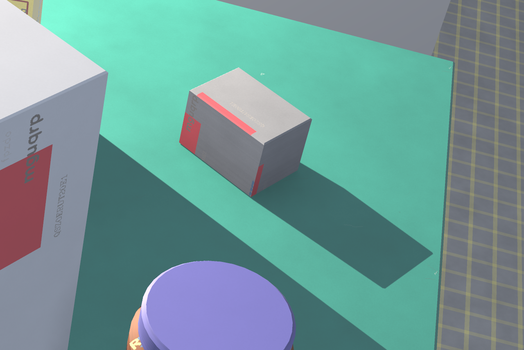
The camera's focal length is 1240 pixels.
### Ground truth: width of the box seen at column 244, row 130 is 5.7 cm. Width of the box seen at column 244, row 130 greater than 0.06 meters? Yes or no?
no

